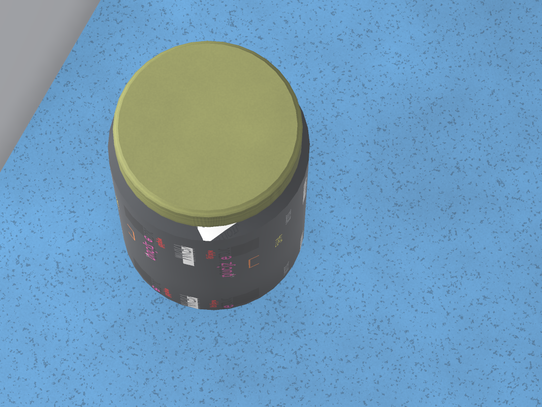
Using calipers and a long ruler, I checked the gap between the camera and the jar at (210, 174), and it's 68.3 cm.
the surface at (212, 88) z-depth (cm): 69.4
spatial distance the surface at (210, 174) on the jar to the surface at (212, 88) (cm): 3.1
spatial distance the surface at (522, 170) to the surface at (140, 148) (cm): 18
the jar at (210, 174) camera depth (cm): 68.3
